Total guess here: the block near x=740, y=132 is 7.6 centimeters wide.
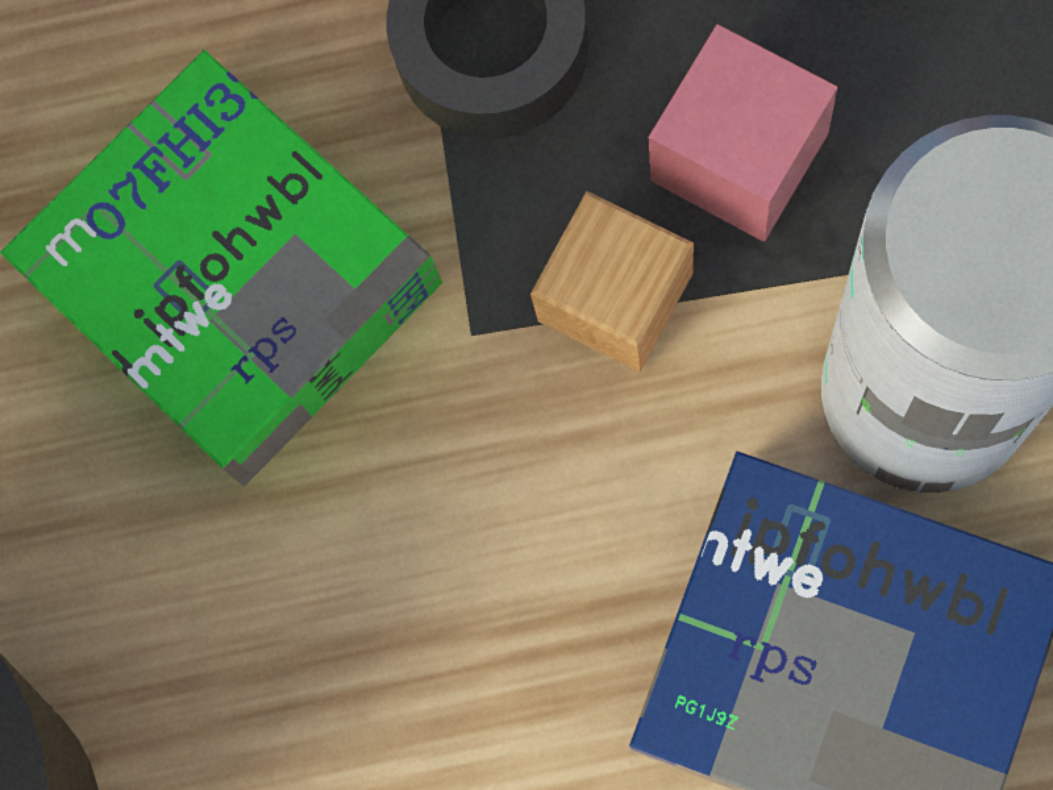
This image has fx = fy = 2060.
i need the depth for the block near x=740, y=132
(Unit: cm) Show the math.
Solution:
Physical size ≈ 4.0 cm
Opposite edges: (674, 96), (807, 168)
Size in the image = √((807 − 674)² + (168 − 96)²) = 151 px
Depth = focal length × physical size ÷ size in the image = 2060 × 4.0 ÷ 151 = 54.6 cm
